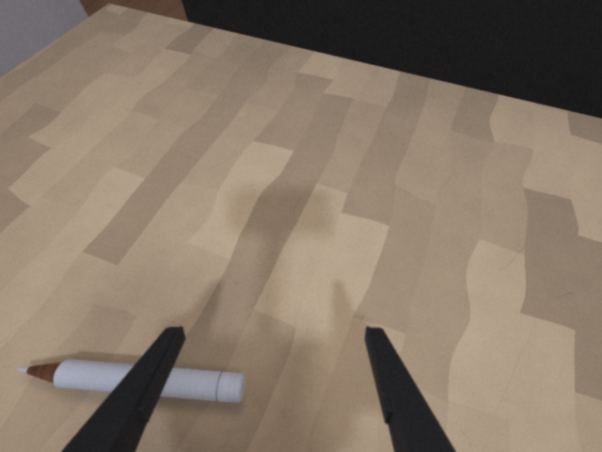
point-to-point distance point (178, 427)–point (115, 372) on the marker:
4.3 centimeters
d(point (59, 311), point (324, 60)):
30.8 centimeters
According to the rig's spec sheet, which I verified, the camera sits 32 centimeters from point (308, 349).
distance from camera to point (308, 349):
32 centimeters
